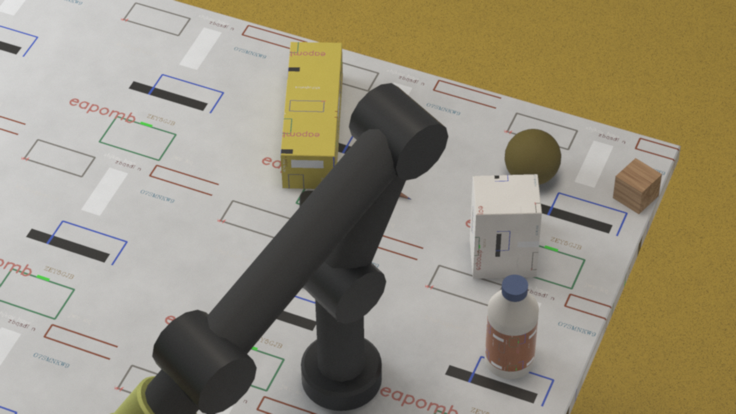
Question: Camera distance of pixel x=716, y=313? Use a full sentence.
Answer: The camera depth at pixel x=716, y=313 is 3.42 m.

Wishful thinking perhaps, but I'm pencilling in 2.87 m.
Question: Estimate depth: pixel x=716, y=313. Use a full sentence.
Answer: Relative to the camera, pixel x=716, y=313 sits at a depth of 3.42 m.

